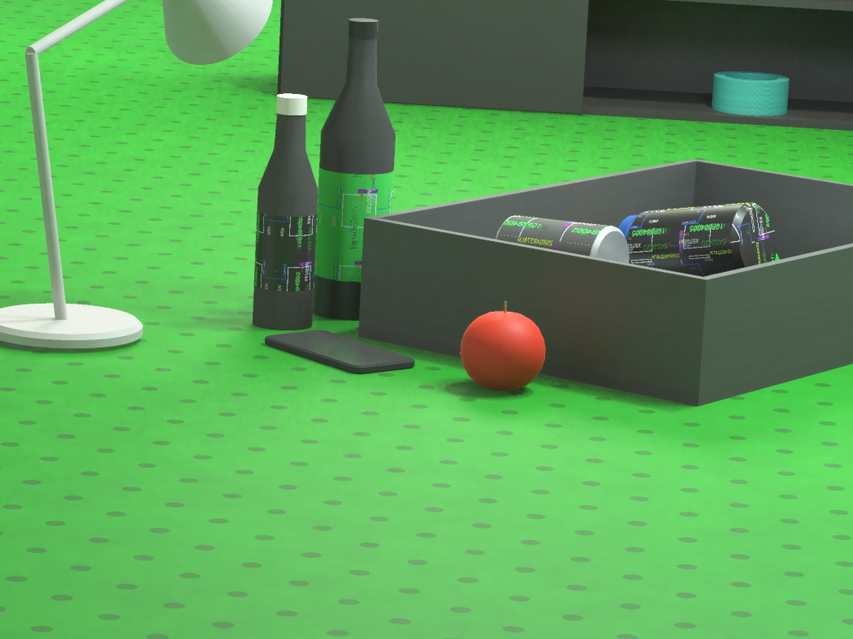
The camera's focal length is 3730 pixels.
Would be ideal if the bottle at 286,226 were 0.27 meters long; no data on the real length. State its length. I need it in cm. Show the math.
Depth ~ 369.0 cm
Edge pixels: (281, 330), (292, 94)
Size in pixels = sqrt((292 - 281)**2 + (330 - 94)**2) = 236 px
Actual size = depth * size in pixels / focal length = 369.0 * 236 / 3730 = 23.3 cm
